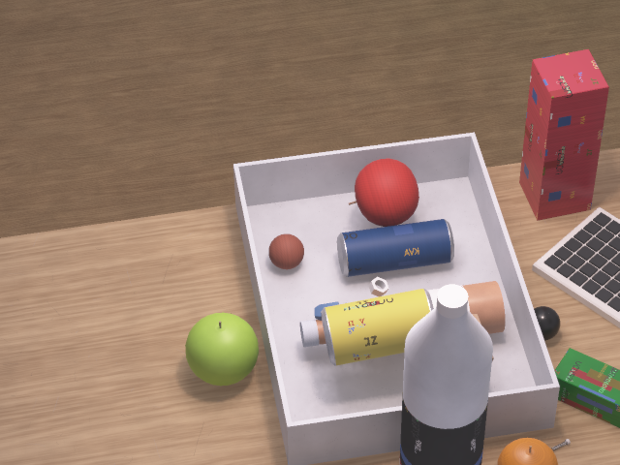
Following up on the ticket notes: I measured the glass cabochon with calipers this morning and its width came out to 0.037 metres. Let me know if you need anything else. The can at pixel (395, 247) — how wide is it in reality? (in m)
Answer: 0.05
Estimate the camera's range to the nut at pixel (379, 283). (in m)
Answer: 2.13
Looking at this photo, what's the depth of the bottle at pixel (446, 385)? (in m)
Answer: 1.81
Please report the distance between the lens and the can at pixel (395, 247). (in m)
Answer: 2.17
